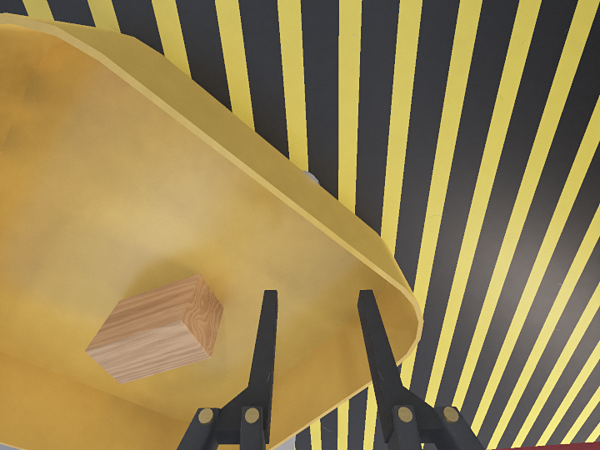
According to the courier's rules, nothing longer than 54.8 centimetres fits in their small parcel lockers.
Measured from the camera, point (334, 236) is 12.5 centimetres away.
